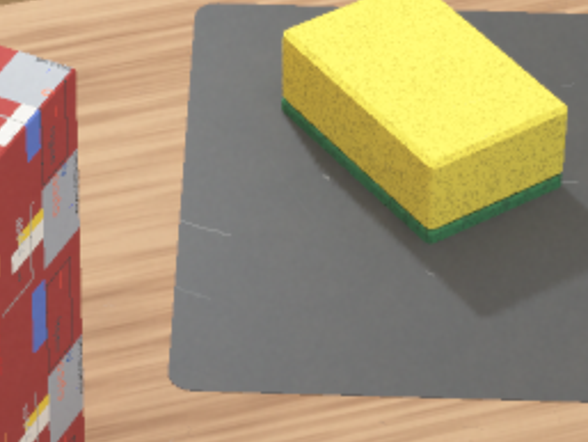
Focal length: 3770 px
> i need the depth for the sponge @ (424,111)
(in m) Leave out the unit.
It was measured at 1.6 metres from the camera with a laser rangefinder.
1.6
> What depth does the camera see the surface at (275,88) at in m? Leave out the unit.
1.68
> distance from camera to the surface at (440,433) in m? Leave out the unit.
1.51
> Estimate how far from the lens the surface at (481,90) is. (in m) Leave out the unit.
1.61
